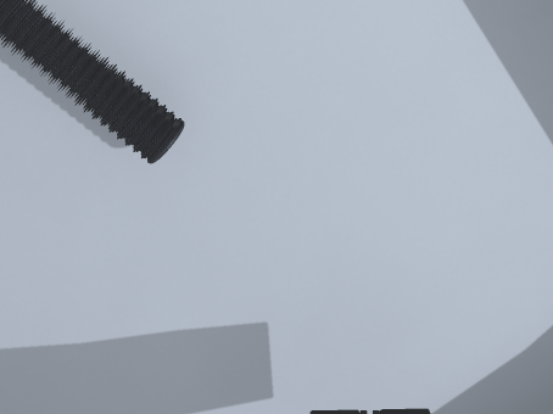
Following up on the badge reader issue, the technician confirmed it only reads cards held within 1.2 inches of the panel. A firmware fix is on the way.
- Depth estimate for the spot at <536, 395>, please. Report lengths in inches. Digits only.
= 6.8
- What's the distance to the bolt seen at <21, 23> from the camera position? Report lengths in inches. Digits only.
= 4.6
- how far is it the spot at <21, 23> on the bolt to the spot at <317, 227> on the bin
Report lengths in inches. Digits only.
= 2.6
